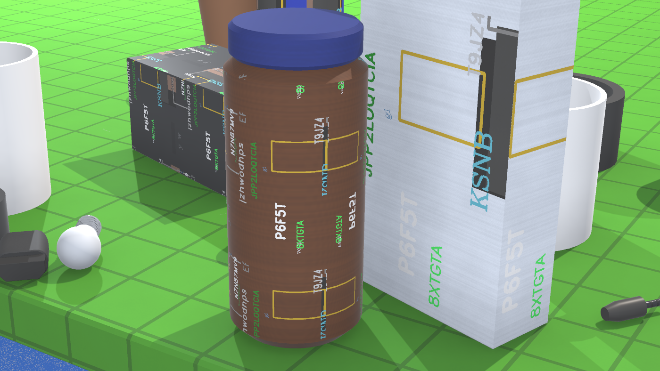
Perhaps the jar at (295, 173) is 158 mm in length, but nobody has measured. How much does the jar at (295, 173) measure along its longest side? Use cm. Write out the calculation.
Depth ≈ 45.2 cm
Opposite edges: (295, 7), (295, 348)
Span in pixels = 348 - 7 = 341 px
Focal length ≈ 1010 px
Actual span = depth * span in pixels / focal length = 45.2 * 341 / 1010 = 15.3 cm
